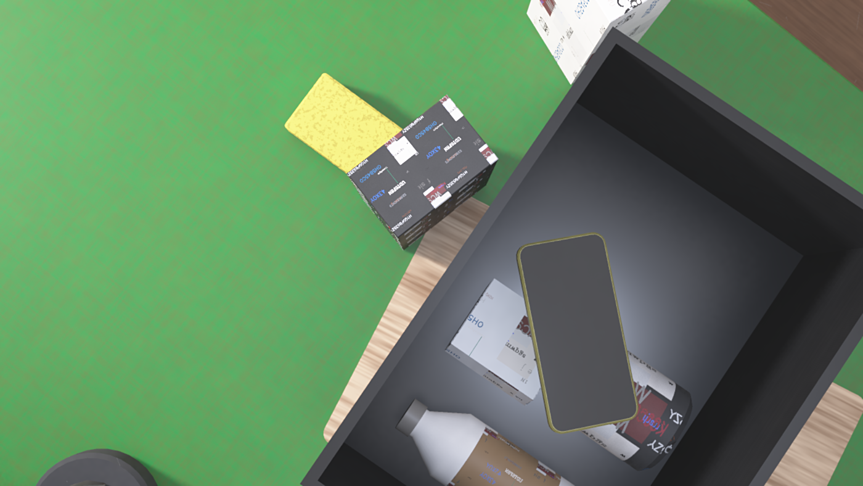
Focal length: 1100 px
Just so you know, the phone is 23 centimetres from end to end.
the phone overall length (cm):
23
